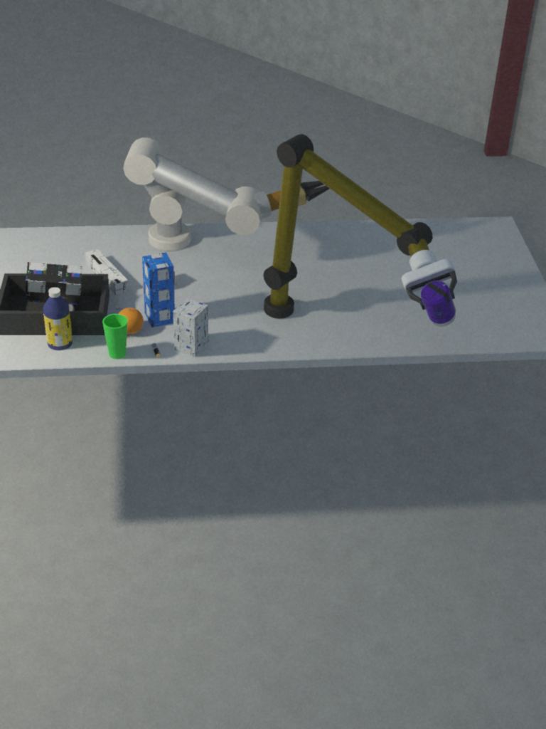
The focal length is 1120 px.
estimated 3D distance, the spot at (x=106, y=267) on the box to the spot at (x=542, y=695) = 1.73 meters.
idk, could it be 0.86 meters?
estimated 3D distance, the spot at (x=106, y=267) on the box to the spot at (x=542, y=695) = 1.73 meters.
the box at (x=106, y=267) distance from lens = 3.36 meters.
